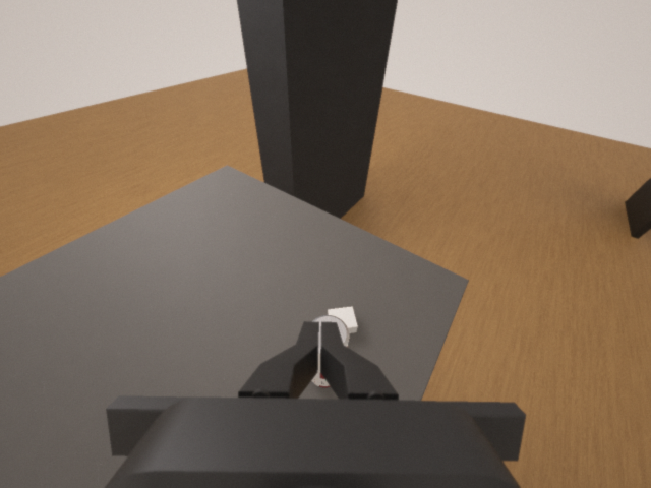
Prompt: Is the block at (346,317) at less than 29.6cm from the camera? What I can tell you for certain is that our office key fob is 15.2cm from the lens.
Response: No.

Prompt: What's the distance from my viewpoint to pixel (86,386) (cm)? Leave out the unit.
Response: 39.3

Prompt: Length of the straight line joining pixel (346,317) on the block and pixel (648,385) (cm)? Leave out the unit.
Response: 175.9

